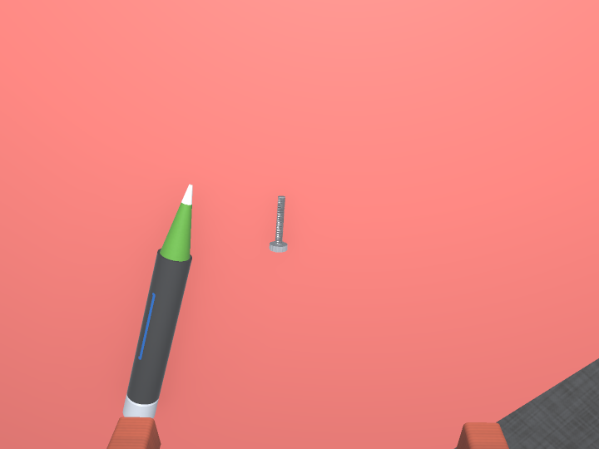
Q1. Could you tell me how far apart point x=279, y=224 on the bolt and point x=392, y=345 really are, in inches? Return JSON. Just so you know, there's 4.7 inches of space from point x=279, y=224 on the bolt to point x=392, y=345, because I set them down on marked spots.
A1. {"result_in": 4.7}

